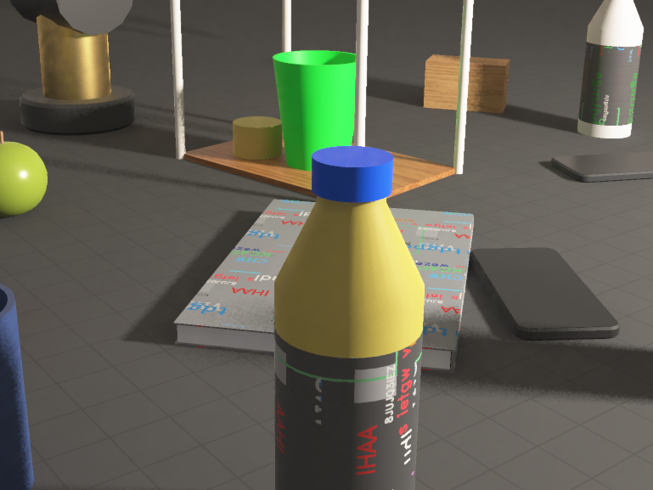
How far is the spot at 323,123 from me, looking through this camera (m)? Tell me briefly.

About 0.874 m.

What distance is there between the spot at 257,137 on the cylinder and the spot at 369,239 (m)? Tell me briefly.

0.604 m

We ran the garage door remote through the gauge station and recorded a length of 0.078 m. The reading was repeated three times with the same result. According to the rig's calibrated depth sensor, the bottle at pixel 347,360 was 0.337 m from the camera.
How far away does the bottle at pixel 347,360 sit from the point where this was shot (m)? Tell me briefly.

The depth is 0.337 m.

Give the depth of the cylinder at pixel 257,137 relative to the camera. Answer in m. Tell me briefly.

The camera is 0.923 m from the cylinder at pixel 257,137.

